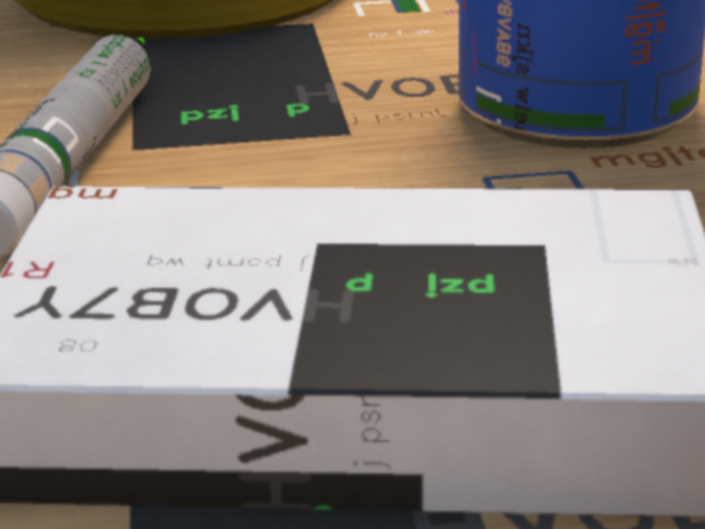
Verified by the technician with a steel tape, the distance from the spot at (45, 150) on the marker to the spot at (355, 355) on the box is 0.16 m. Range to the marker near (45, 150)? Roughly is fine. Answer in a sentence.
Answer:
The distance between the lens and the marker near (45, 150) is 0.42 m.
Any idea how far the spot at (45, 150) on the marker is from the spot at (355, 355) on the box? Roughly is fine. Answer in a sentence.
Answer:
In the real scene, the spot at (45, 150) on the marker and the spot at (355, 355) on the box are separated by 0.16 m, point to point.
